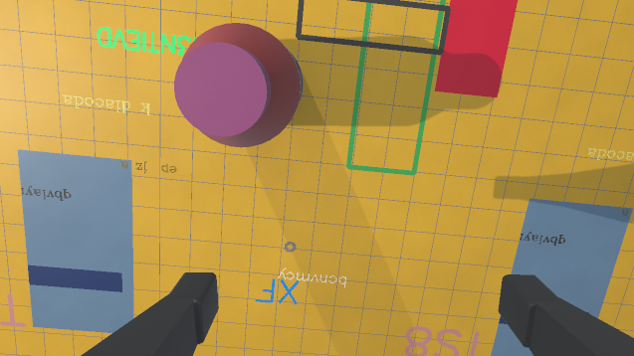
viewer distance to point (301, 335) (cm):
28.1
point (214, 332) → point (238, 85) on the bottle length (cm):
21
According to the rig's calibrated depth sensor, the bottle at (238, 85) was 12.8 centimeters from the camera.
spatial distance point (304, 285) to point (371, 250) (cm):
5.2
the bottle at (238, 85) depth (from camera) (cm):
12.8
